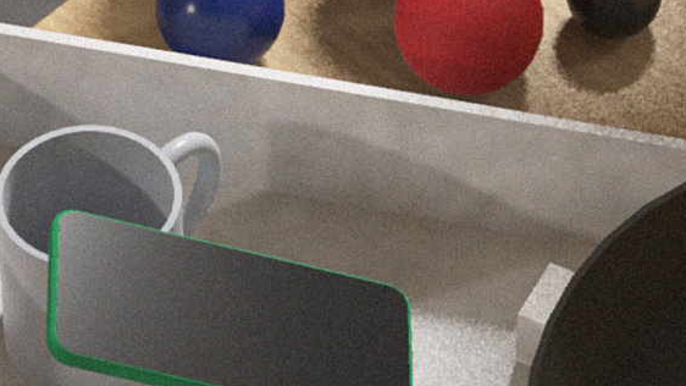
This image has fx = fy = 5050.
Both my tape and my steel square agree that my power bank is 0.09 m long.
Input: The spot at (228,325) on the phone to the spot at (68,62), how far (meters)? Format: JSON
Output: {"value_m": 0.18}
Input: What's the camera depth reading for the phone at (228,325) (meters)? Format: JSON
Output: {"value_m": 2.01}
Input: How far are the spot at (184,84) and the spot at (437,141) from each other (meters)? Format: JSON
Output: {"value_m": 0.11}
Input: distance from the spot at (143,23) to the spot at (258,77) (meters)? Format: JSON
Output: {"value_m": 0.13}
